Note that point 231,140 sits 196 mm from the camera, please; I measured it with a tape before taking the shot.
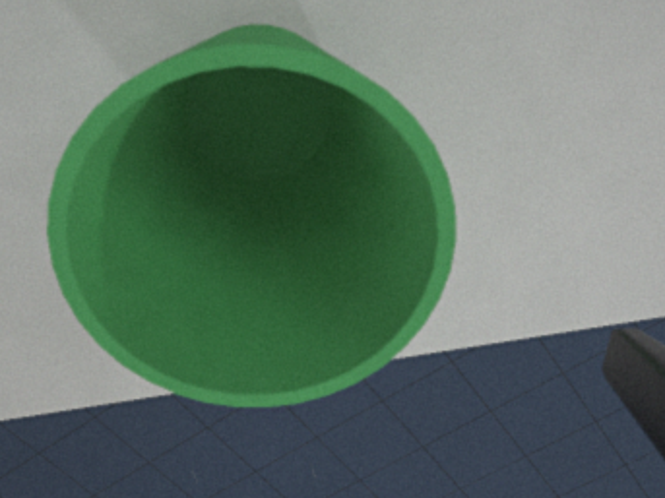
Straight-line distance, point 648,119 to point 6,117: 208 mm.
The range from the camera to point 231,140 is 196 mm.
